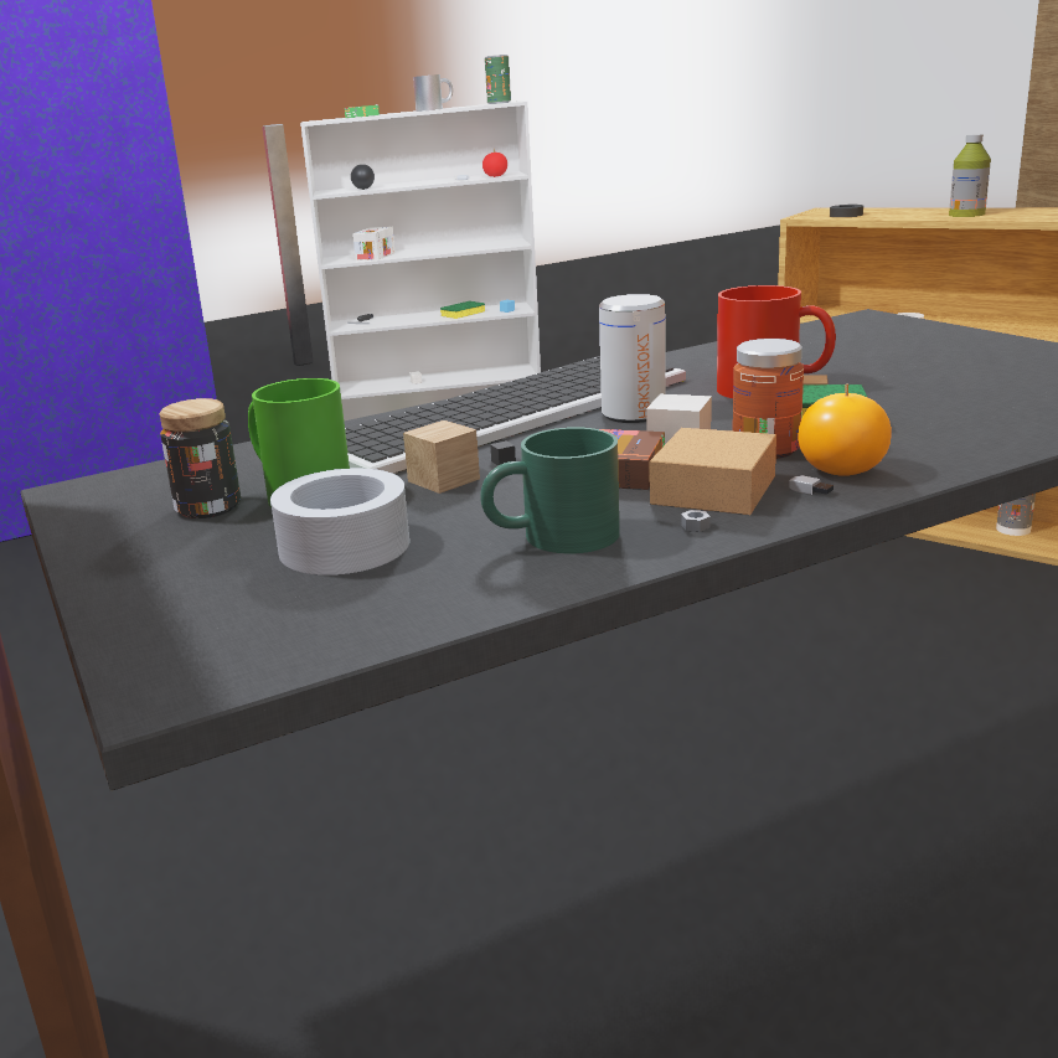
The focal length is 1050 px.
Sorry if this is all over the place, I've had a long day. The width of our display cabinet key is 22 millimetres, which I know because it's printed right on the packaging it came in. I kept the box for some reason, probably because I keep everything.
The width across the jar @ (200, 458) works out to 59 millimetres.
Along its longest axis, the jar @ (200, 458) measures 104 millimetres.
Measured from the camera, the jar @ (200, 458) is 918 millimetres away.
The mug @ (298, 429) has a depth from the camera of 907 millimetres.
